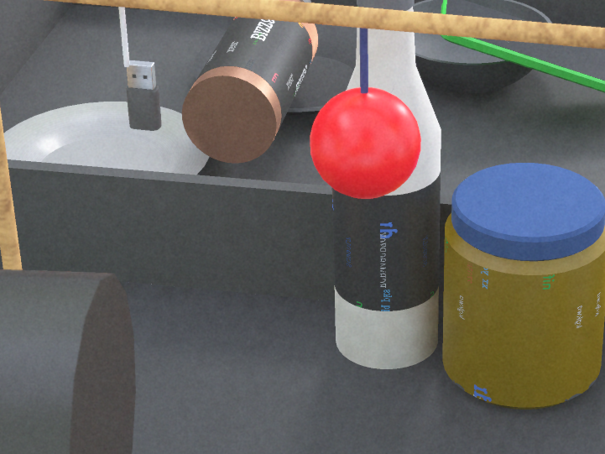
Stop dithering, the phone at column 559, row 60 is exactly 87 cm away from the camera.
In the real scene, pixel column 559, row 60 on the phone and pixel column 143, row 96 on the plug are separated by 35 cm, point to point.
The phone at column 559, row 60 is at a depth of 87 cm.
